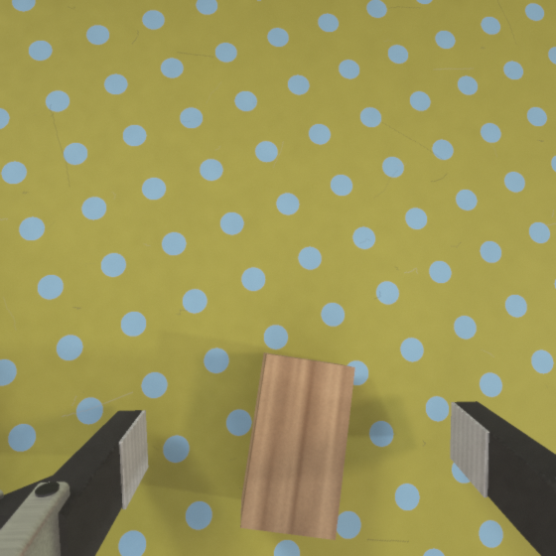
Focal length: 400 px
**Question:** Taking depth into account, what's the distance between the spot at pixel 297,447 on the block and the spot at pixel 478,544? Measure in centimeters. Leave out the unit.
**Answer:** 8.2

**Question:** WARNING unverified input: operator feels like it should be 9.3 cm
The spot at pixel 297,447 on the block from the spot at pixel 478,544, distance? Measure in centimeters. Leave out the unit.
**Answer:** 8.2

